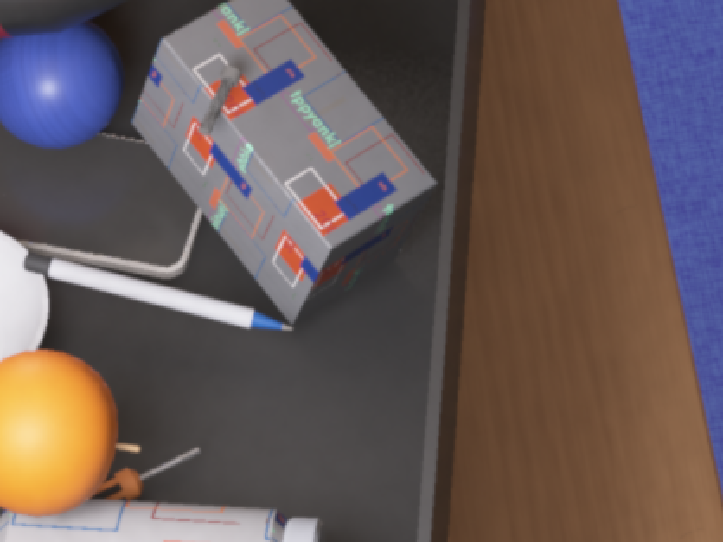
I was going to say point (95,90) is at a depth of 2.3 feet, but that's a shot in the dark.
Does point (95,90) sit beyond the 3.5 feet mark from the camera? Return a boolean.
true
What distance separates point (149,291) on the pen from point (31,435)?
about 0.5 feet
